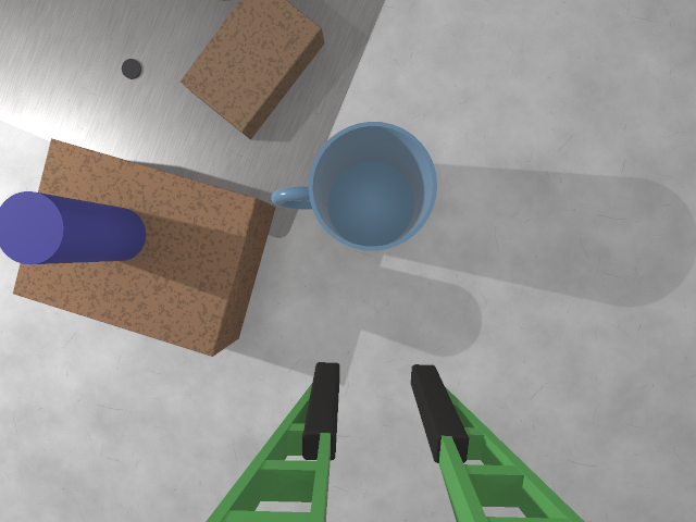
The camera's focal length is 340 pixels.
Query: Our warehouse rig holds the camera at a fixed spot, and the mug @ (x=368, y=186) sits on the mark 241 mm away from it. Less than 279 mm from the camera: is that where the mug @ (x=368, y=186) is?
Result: yes
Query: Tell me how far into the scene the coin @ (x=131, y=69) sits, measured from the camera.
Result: The camera is 250 mm from the coin @ (x=131, y=69).
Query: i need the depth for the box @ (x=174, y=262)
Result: That's 208 mm.
